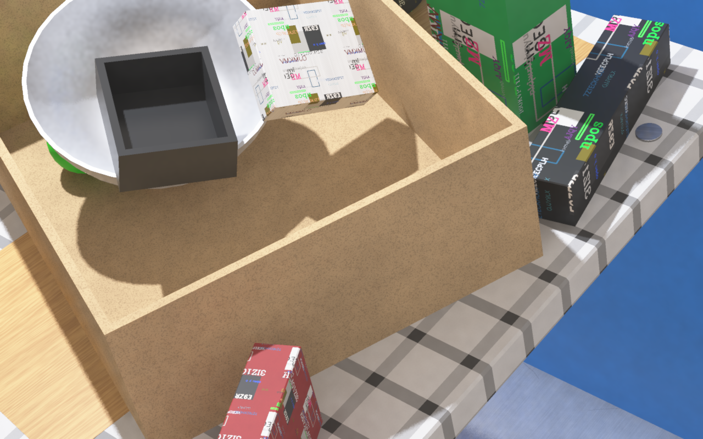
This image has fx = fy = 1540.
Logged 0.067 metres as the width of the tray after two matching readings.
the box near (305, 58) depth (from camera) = 0.859 metres
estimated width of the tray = 0.067 metres
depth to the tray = 0.86 metres
